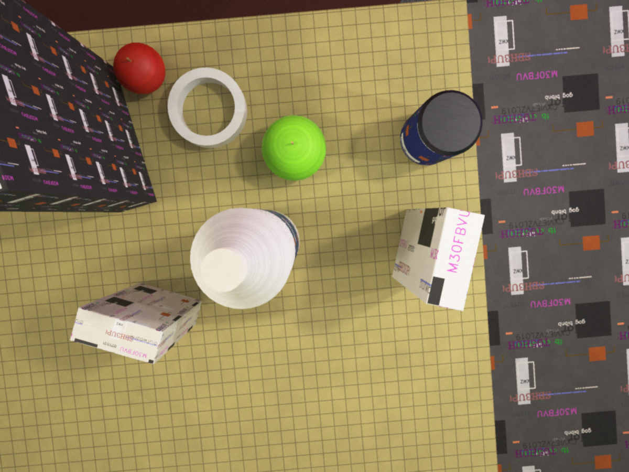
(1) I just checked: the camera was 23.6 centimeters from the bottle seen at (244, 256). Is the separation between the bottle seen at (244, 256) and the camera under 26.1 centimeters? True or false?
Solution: true
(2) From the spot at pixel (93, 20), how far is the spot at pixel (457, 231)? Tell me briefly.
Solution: From the spot at pixel (93, 20) to the spot at pixel (457, 231) it is 71.2 centimeters.
